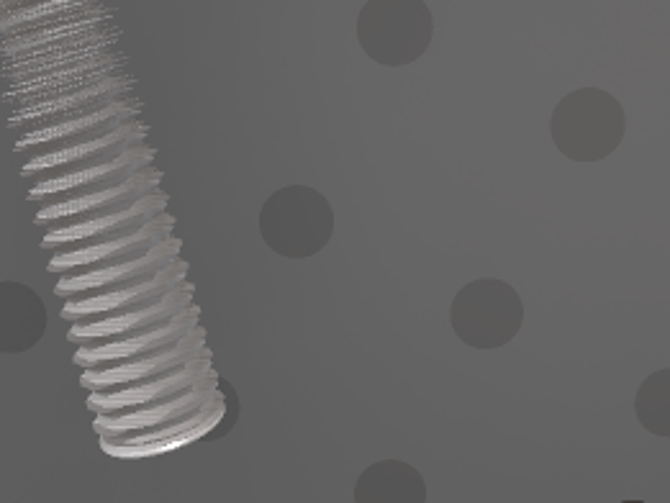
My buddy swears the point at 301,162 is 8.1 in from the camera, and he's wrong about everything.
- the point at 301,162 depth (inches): 7.1
